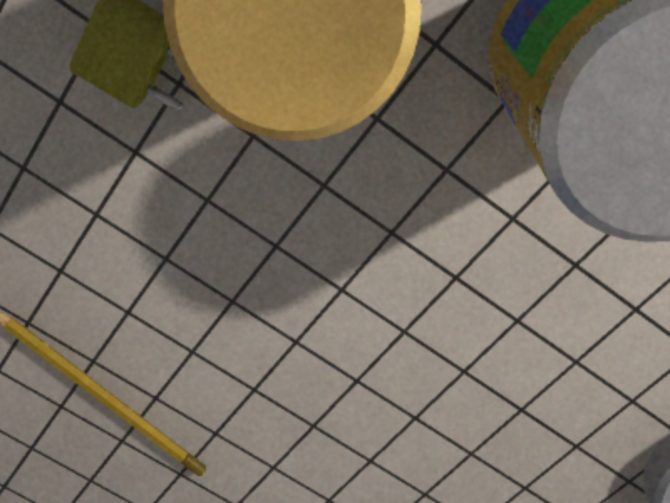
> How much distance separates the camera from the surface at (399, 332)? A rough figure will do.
Roughly 37 cm.
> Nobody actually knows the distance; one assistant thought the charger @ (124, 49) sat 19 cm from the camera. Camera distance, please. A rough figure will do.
That's 28 cm.
